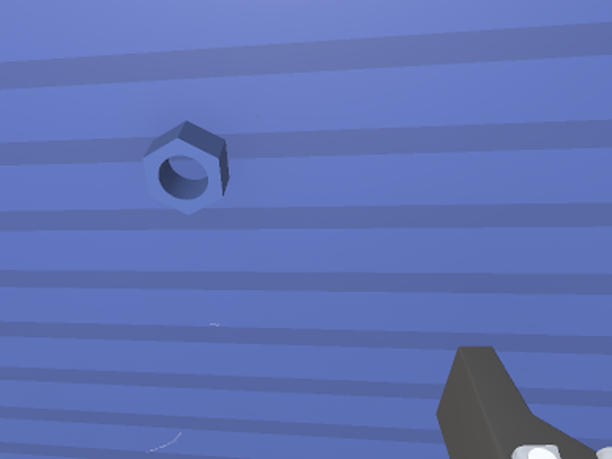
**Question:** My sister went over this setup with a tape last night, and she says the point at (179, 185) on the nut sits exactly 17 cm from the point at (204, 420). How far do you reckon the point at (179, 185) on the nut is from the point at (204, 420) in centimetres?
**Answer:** 17

